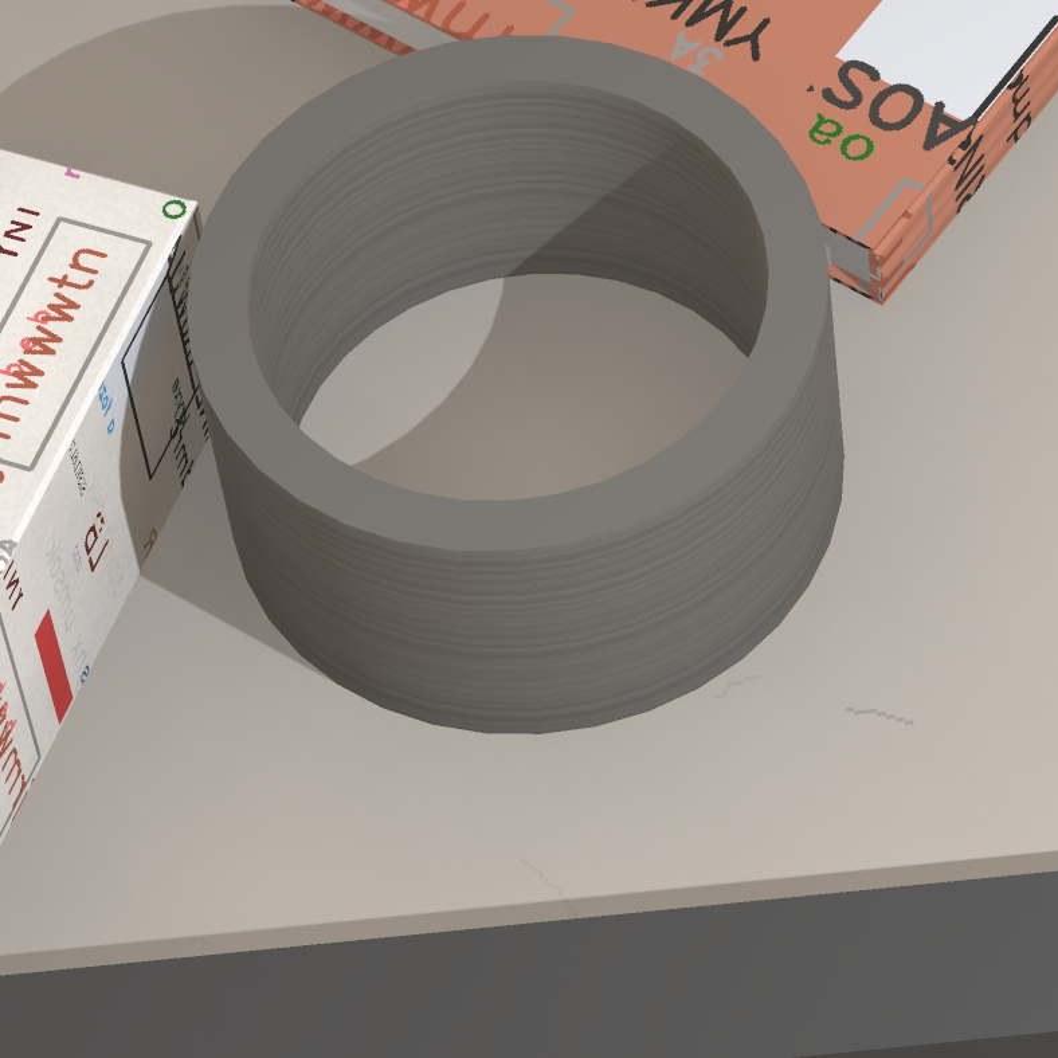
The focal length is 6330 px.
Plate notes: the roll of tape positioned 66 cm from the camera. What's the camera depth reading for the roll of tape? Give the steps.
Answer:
Distance = 66.0 cm (given)
There's nothing to calculate: the depth is 66.0 cm.
